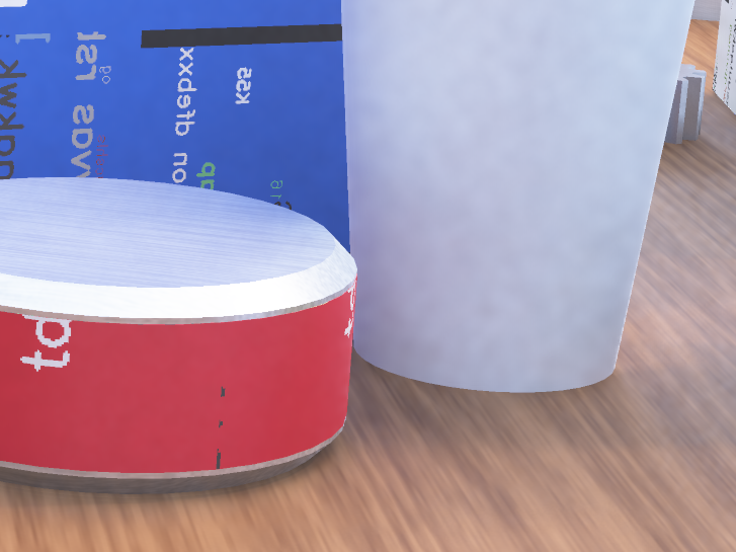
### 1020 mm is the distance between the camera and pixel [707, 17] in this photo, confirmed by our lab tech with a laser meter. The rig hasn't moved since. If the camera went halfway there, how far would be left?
510 mm

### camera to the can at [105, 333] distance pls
511 mm

